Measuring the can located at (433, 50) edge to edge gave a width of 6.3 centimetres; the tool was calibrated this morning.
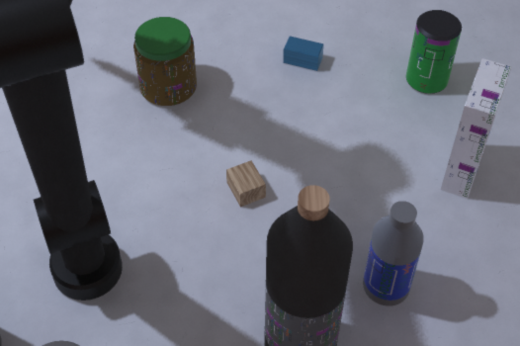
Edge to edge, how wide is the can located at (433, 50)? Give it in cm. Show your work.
True size ≈ 6.3 cm (your figure)
So the width is 6.3 cm.
